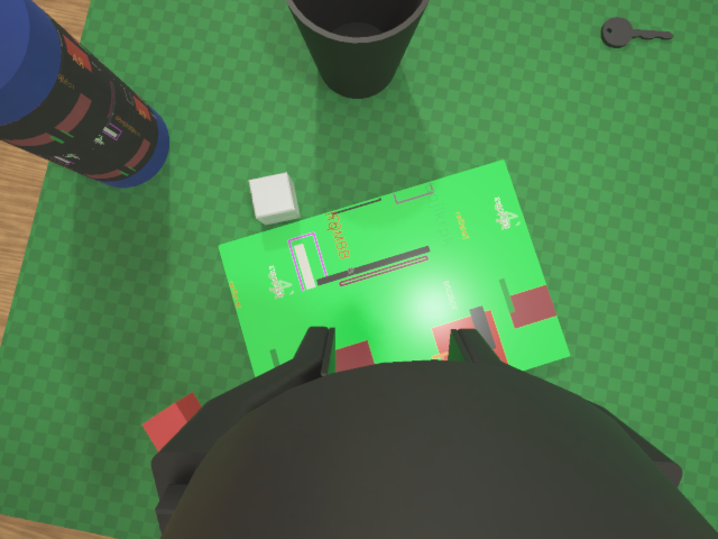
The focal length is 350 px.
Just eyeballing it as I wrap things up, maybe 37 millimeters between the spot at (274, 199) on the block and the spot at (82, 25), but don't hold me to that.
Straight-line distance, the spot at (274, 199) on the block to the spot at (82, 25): 1333 millimeters.
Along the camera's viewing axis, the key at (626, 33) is 262 millimeters out.
